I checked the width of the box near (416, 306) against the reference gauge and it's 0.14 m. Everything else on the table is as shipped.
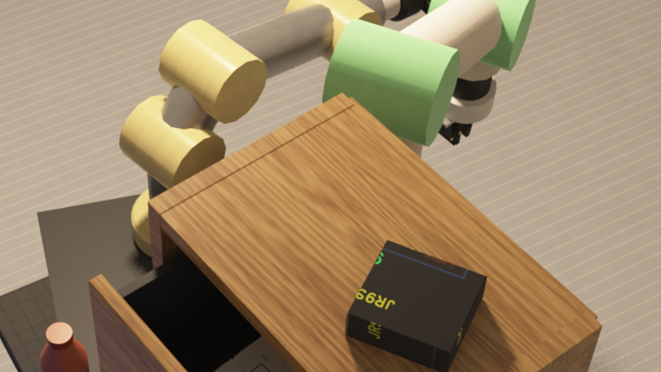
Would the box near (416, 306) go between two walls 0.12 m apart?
No.
